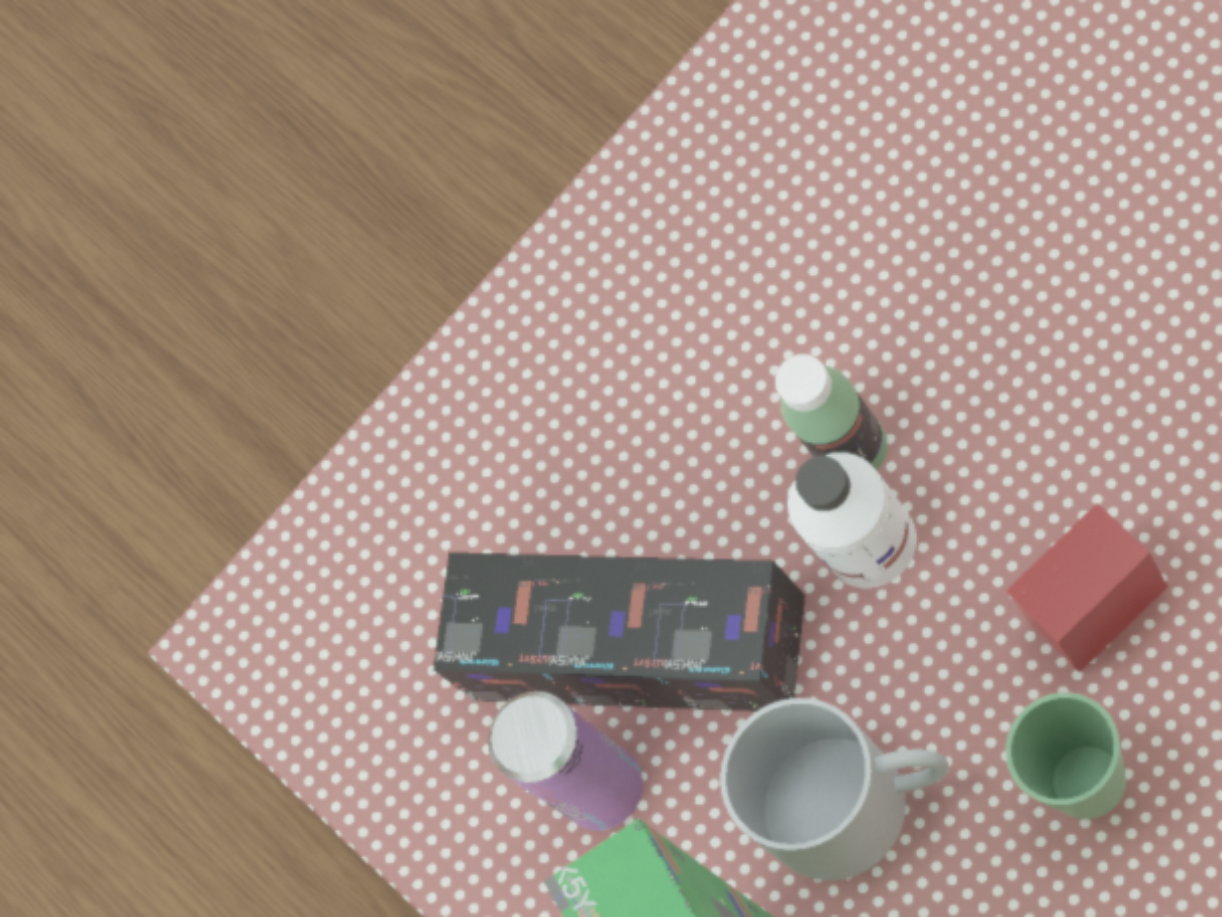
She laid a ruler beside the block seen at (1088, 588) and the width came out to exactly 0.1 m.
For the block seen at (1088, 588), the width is 0.1 m.
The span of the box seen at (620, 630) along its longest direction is 0.29 m.
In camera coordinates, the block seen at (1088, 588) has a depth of 2.58 m.
